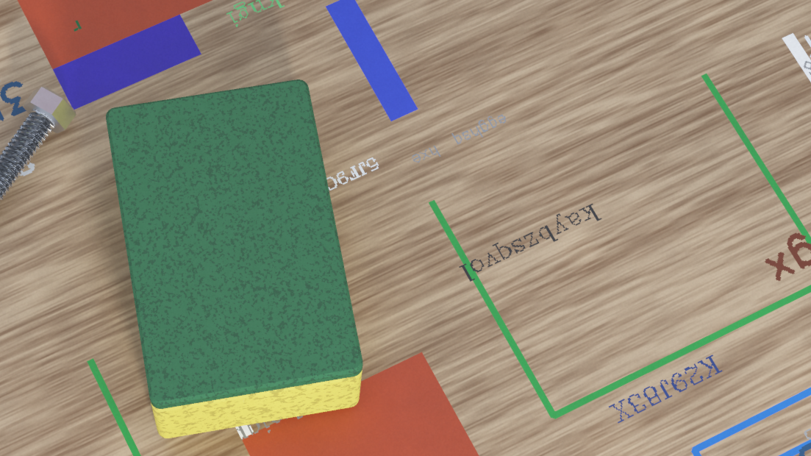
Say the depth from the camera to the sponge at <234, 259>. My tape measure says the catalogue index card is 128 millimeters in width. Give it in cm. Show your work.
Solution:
True size ≈ 6.9 cm
Opposite edges: (130, 274), (338, 240)
Size in the image = √((338 − 130)² + (274 − 240)²) = 211 px
Focal length ≈ 1910 px
Depth = focal length × true size / size in the image = 1910 × 6.9 / 211 = 62.5 cm
